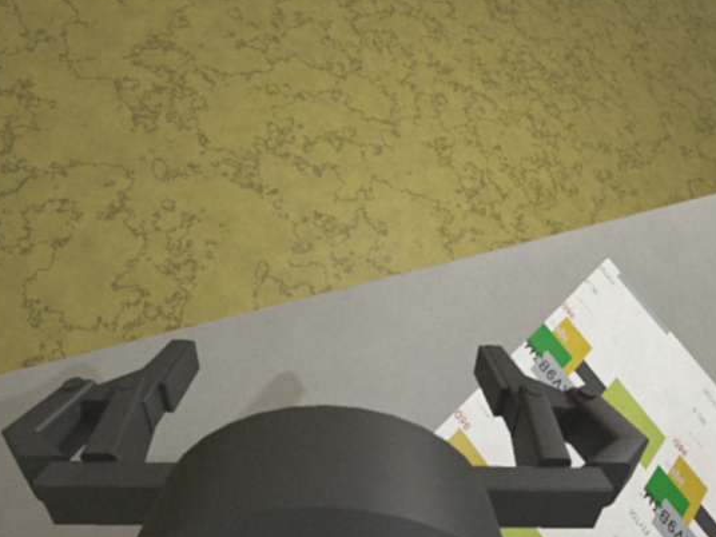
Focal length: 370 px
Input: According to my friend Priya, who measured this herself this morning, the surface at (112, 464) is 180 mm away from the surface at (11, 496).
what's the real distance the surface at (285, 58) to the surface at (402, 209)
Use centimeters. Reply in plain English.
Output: 86.2 cm
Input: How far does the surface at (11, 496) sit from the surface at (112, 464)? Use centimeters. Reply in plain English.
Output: It's 18 cm, as stated.
